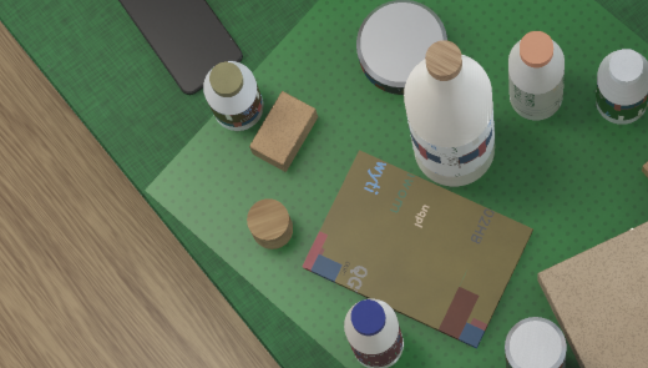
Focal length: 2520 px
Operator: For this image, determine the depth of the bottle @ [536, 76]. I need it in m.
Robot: 2.2
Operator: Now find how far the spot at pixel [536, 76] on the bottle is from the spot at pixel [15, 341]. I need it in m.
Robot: 1
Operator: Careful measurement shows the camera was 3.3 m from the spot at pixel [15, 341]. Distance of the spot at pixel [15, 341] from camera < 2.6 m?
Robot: No
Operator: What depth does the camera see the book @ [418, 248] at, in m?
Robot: 2.5
